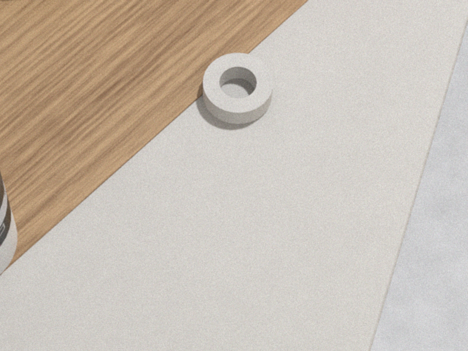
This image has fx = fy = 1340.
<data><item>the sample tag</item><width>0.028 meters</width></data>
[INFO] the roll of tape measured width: 0.059 meters
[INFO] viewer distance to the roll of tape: 1.152 meters
